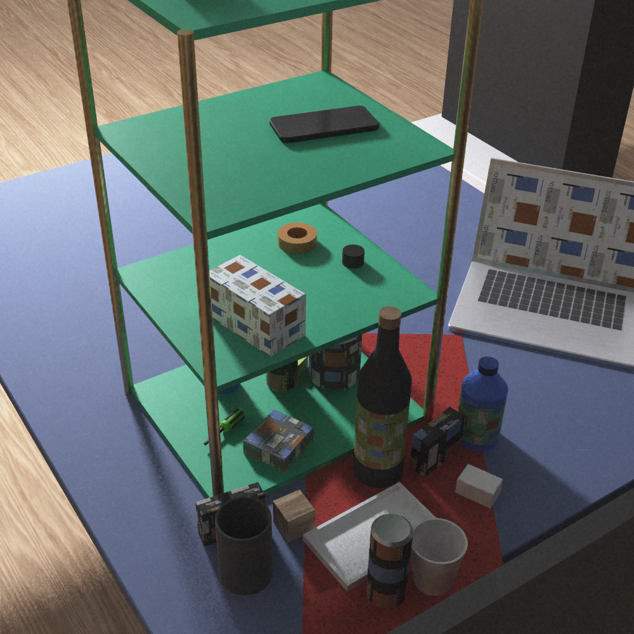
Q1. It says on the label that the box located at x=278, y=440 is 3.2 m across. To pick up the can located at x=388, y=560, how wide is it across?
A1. 2 inches.

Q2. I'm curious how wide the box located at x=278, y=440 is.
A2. Roughly 3.2 inches. The 3.2 m figure must have the wrong number or unit.

